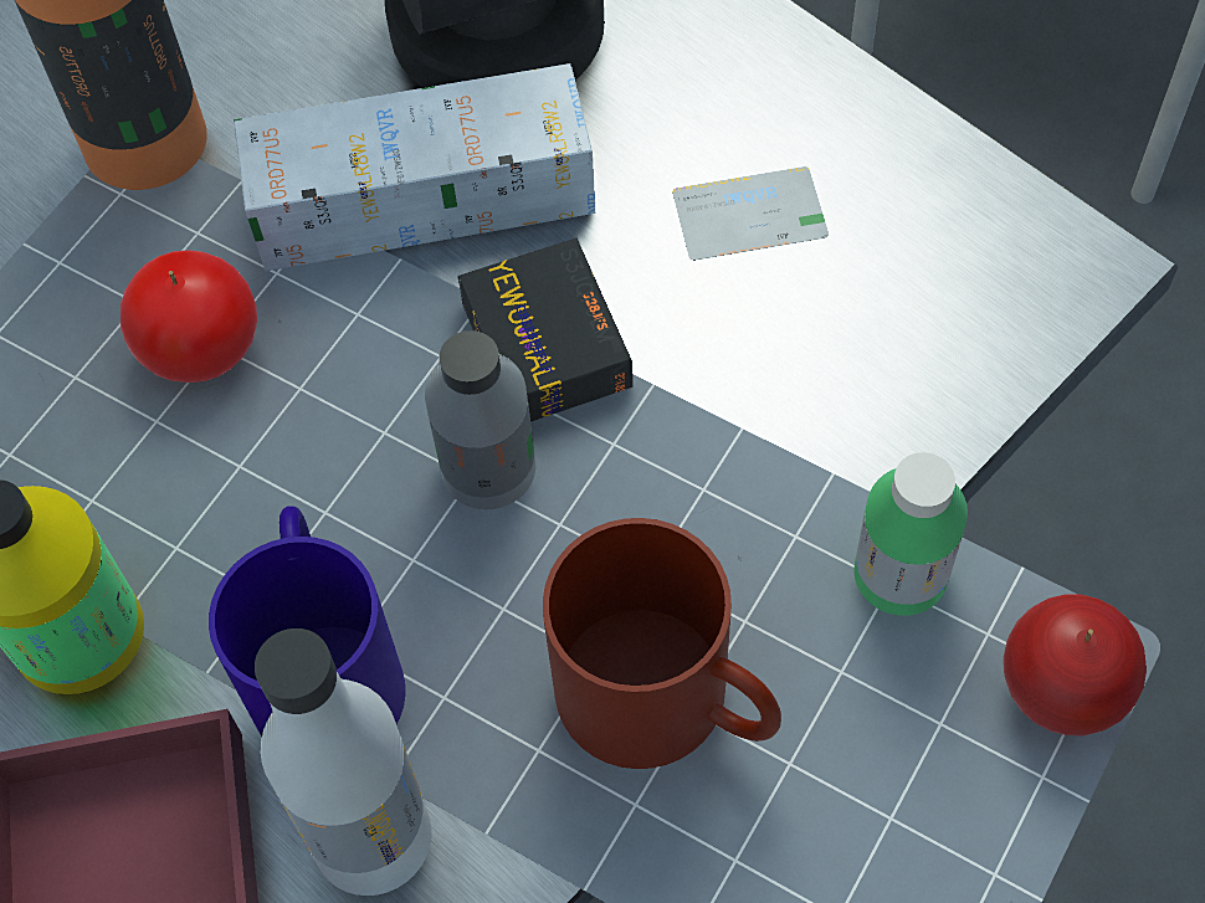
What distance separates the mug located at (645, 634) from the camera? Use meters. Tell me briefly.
Maybe 1.001 m.
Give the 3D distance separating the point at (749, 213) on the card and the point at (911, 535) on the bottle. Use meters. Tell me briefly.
Estimated: 0.28 m.
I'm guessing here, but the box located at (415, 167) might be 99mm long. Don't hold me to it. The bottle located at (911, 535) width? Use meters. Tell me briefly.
Approximately 0.049 m.
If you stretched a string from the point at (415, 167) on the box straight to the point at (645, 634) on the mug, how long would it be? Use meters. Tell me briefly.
Close to 0.3 m.
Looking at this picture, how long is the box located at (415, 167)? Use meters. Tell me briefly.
Around 0.198 m long.
